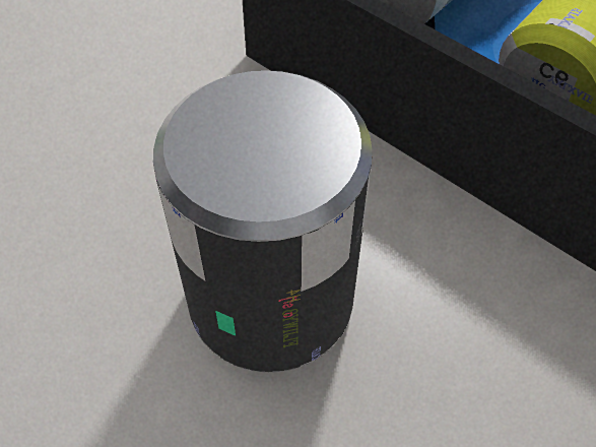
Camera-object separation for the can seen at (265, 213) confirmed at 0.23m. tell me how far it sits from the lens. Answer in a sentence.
That's given as 0.23m.
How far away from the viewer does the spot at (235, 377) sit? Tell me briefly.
Depth: 0.315m.
